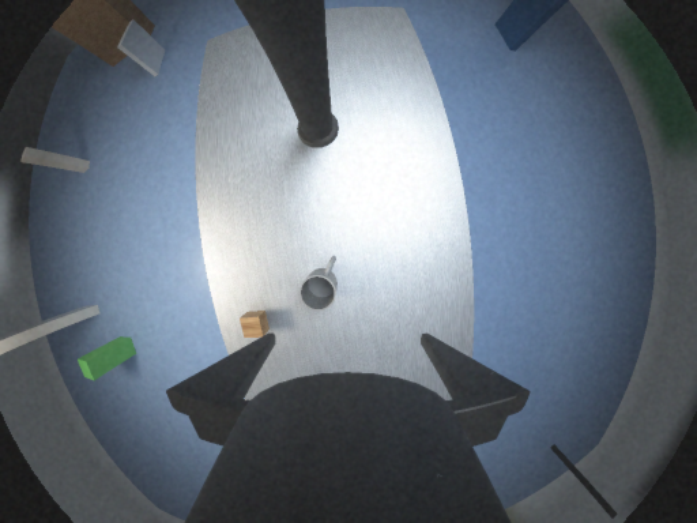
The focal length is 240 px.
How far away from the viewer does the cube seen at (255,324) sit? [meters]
0.46 metres.
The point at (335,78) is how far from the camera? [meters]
0.447 metres.
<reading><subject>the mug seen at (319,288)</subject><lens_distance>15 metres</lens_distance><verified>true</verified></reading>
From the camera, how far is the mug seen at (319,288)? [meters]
That 15 metres doesn't fit this picture. I'd estimate 0.497 metres.
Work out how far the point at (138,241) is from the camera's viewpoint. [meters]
1.1 metres.
